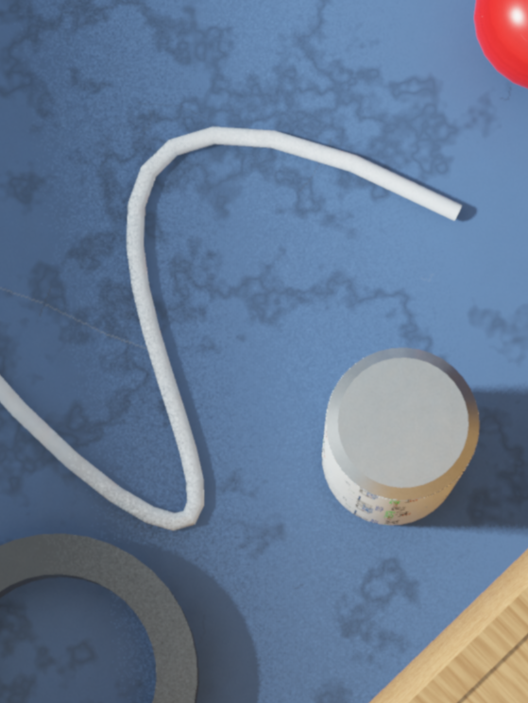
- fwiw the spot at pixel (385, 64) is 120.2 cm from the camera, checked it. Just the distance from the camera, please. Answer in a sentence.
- Measured from the camera, the spot at pixel (385, 64) is 120.2 cm away.
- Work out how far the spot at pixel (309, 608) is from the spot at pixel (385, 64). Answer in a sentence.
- A straight line from the spot at pixel (309, 608) to the spot at pixel (385, 64) would be 21.6 cm long.
